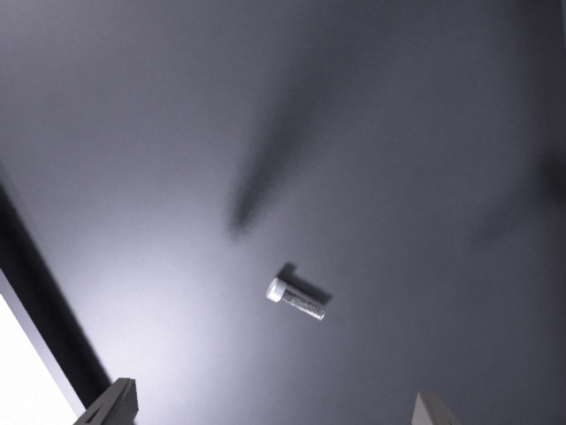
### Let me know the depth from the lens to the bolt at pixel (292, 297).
0.15 meters.

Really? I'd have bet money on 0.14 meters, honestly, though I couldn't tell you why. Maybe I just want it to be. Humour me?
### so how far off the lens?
0.15 meters.

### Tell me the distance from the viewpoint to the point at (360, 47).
0.13 meters.

